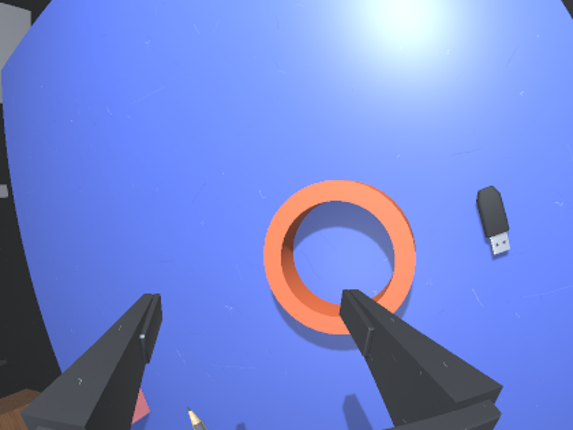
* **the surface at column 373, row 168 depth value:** 227 mm
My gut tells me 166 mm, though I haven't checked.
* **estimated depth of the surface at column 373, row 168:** 227 mm
